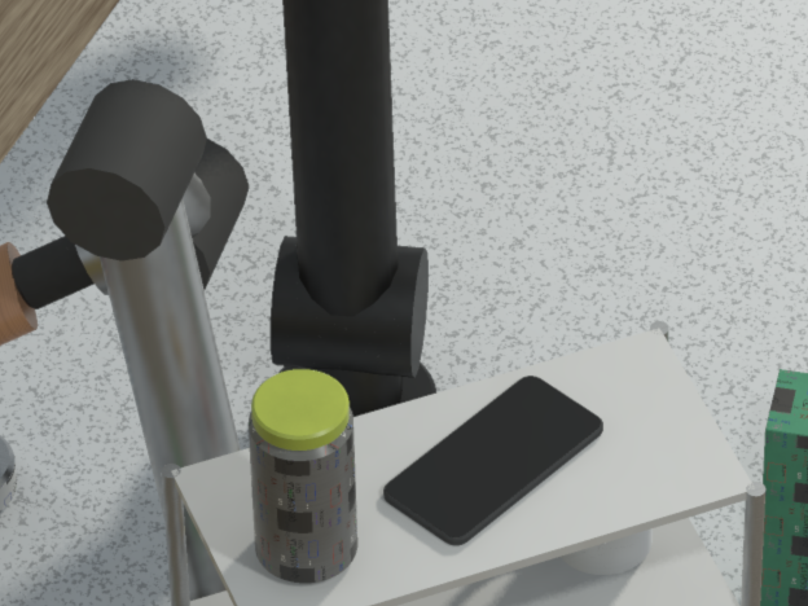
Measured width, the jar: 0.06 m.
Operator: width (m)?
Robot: 0.06
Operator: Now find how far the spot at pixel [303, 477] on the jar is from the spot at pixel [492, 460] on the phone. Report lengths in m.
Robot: 0.17
